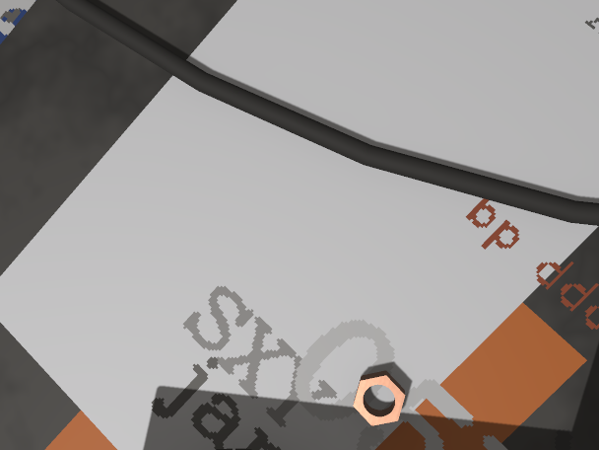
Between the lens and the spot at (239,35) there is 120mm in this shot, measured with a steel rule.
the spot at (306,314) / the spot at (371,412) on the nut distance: 22mm
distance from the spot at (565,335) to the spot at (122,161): 92mm
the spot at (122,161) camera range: 123mm
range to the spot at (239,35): 120mm
